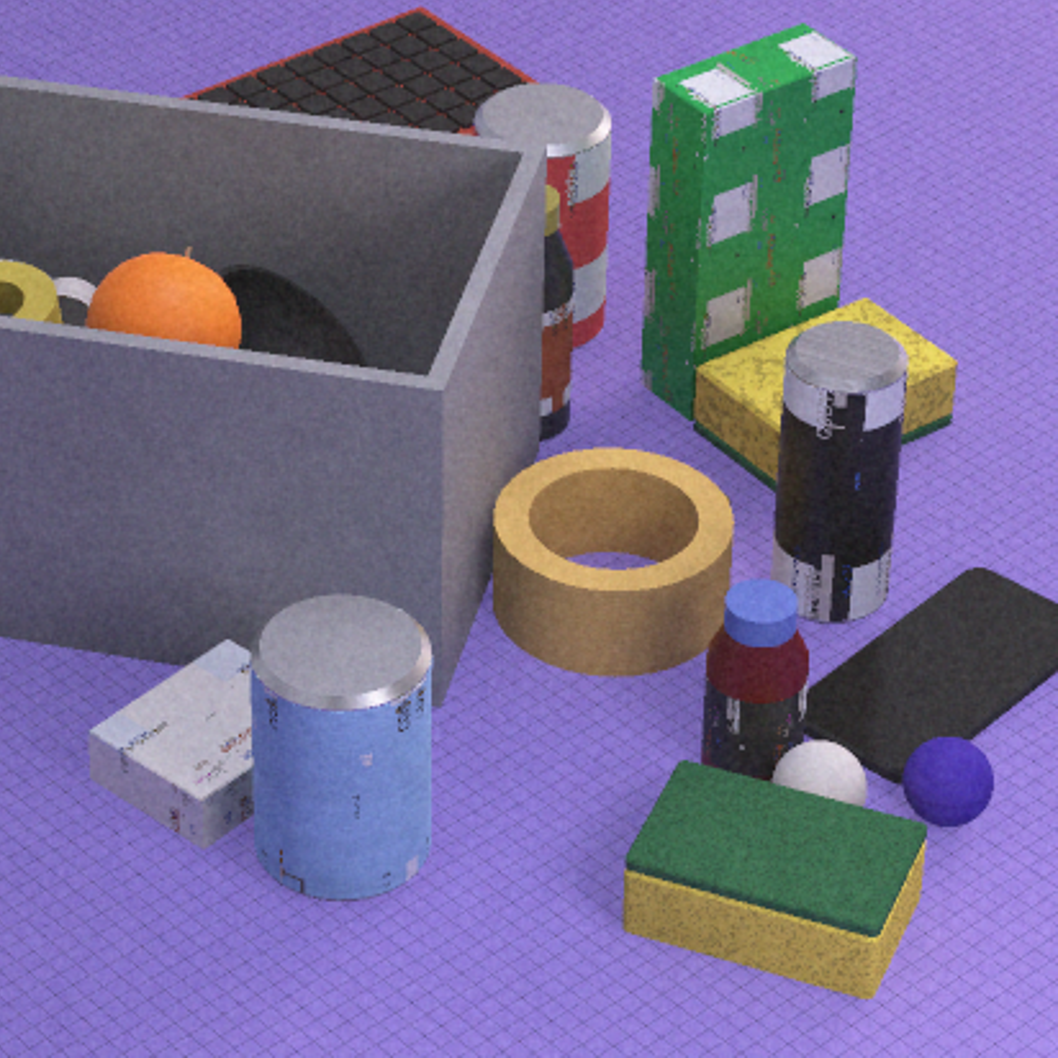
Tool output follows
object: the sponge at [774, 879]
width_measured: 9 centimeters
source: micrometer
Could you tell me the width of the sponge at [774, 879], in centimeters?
9 centimeters

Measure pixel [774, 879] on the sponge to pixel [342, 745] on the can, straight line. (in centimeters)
21 centimeters

